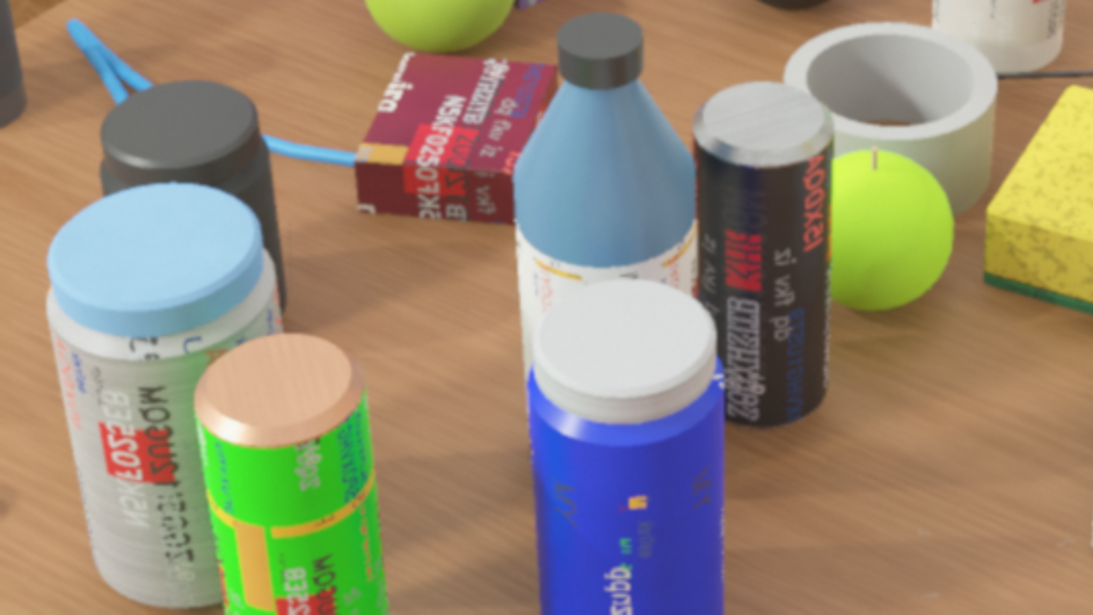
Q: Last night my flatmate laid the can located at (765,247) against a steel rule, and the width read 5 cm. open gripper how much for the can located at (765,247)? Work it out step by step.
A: Physical size = 5.0 cm (your figure)
So the width is 5.0 cm.
